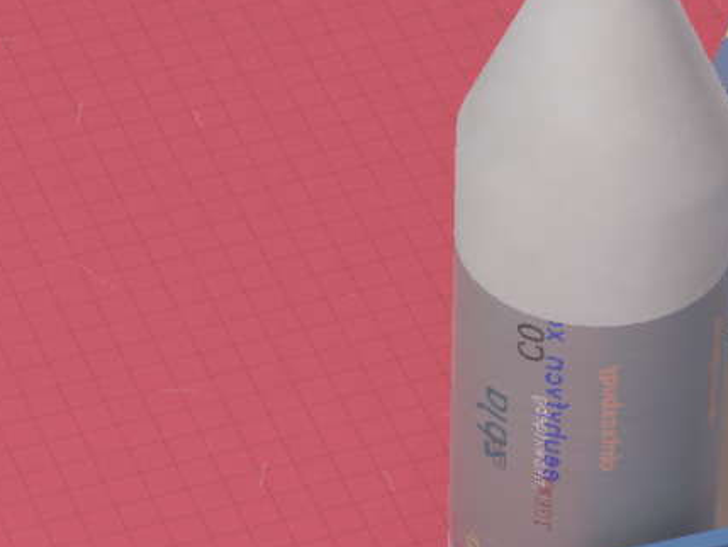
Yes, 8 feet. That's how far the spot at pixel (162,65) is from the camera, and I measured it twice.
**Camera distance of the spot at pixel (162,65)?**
8 feet.

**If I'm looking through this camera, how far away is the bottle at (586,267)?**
6.5 feet.

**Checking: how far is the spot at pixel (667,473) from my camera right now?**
6.8 feet.

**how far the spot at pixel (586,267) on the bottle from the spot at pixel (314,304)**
1.1 feet.

